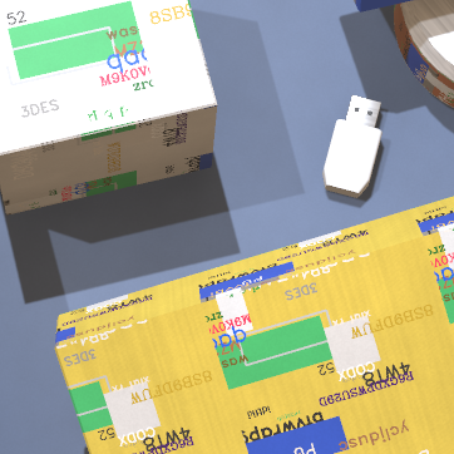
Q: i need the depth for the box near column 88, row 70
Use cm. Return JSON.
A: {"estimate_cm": 85.6}
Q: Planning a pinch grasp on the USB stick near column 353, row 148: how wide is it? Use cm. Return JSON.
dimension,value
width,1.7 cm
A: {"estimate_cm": 1.7}
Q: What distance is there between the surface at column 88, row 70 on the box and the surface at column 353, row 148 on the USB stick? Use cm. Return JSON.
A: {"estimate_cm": 11.3}
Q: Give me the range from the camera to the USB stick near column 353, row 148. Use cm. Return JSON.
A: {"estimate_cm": 83.9}
